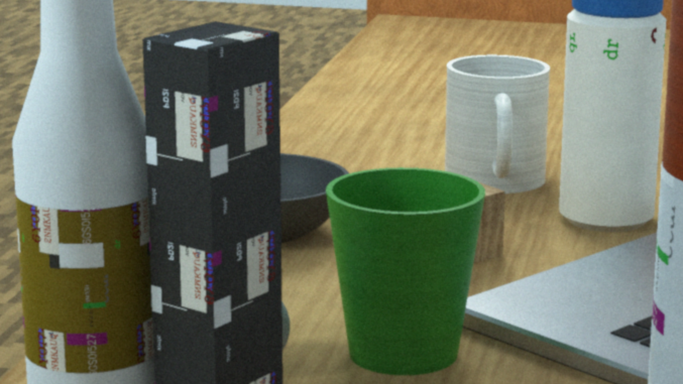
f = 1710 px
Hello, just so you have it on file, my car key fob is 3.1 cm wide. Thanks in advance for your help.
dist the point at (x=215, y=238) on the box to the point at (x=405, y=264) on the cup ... 13.4 cm.
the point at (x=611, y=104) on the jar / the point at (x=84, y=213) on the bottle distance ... 41.6 cm.
